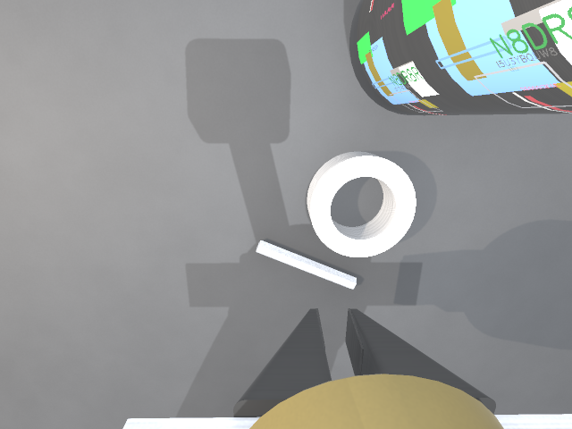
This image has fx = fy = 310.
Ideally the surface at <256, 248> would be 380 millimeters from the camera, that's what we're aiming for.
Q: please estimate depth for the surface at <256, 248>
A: 175 millimeters
